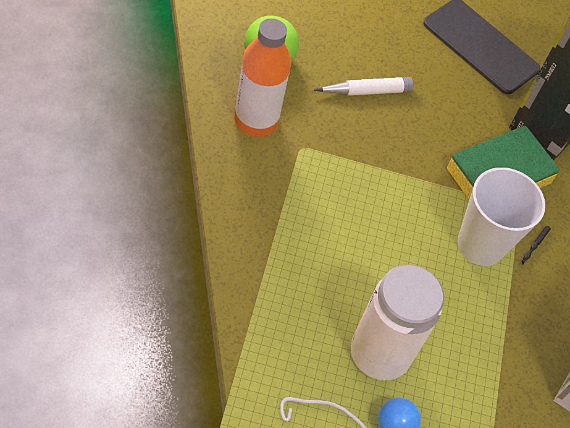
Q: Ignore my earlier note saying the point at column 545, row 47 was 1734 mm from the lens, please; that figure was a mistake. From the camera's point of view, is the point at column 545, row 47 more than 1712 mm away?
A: no
